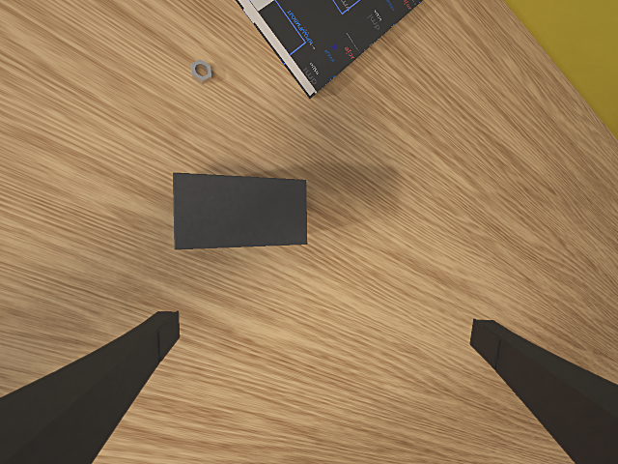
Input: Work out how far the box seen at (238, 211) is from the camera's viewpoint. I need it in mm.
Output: 210 mm
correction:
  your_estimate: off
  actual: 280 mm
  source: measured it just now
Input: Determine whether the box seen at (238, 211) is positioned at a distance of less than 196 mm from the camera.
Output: no
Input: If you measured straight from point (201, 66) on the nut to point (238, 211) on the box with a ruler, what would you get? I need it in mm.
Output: 208 mm
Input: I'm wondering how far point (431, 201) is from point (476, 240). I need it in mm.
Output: 133 mm
